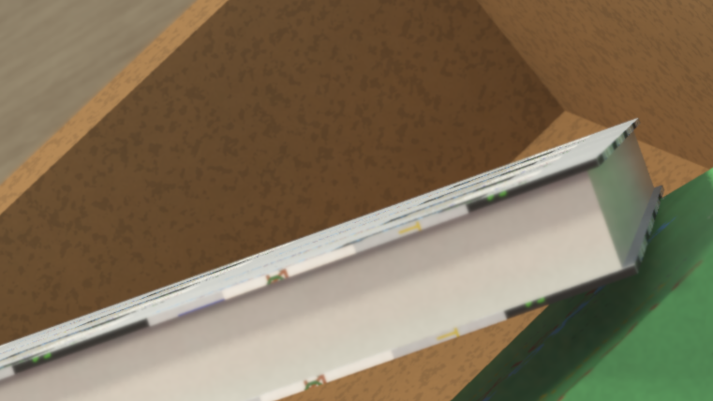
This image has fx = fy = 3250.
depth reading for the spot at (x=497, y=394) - 45 centimeters
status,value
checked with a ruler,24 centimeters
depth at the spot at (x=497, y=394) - 24 centimeters
